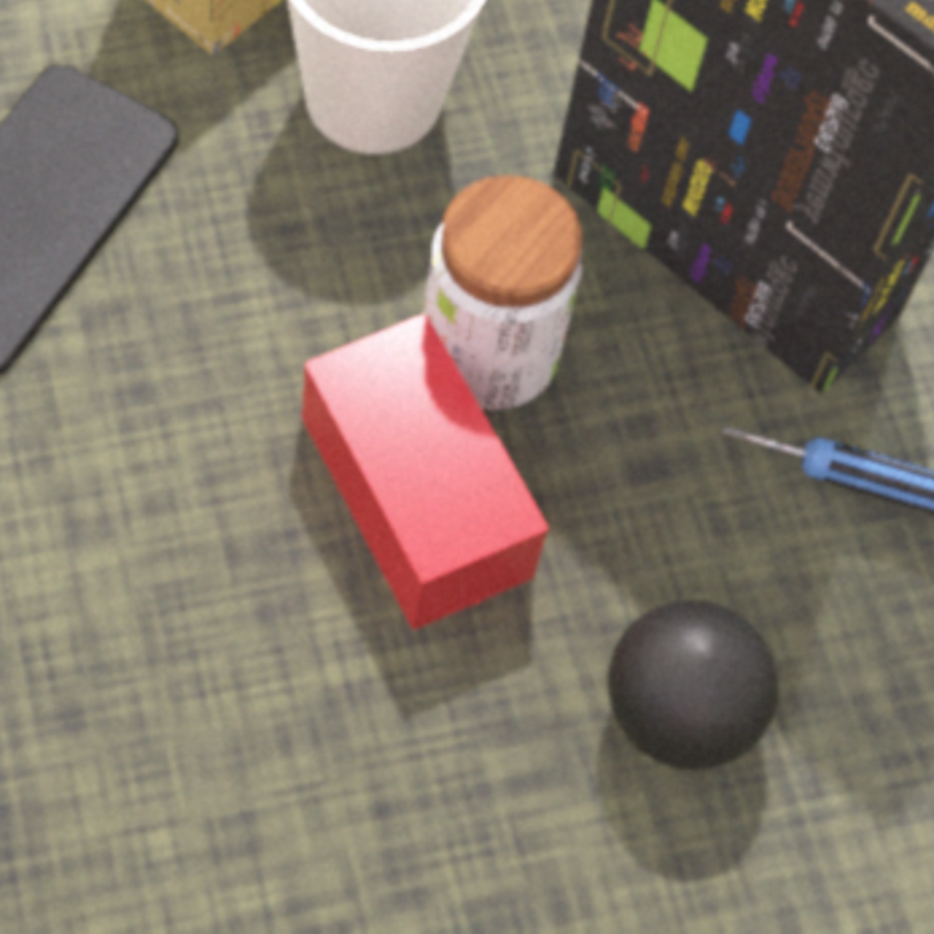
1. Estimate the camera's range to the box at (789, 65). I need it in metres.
0.924
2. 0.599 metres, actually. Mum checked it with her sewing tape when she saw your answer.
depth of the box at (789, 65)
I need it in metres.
0.599
